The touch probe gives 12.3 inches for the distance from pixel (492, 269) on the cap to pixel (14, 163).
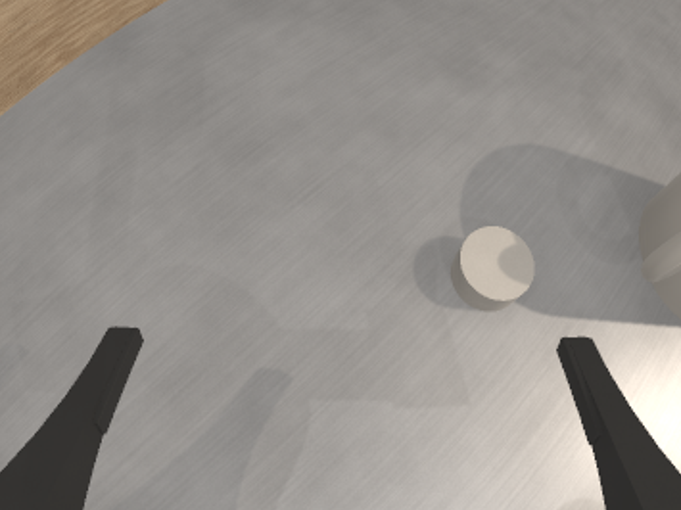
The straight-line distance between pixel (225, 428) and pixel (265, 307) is 2.6 inches.
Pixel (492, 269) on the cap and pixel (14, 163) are 12.3 inches apart.
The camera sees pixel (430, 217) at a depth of 10.6 inches.
